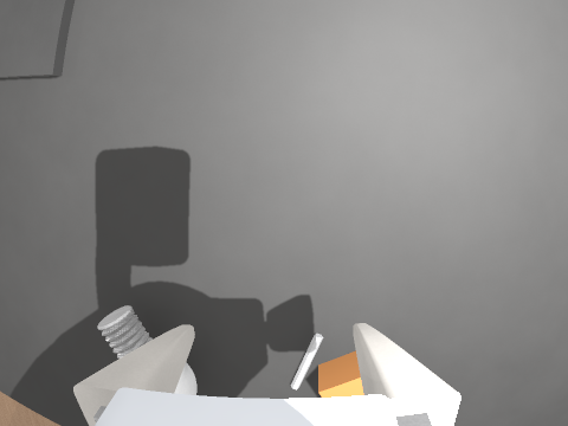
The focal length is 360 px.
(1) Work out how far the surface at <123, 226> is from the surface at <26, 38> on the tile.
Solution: Around 14cm, point to point.
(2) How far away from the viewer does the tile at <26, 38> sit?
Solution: Approximately 16.7cm.
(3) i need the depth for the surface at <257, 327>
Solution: Maybe 20.9cm.
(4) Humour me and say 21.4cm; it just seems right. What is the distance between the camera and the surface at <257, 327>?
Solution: The camera is 20.9cm from the surface at <257, 327>.
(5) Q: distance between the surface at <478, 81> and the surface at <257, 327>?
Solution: Looks like 19.1cm.
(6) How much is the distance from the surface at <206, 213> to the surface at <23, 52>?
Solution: I get 16.2cm.
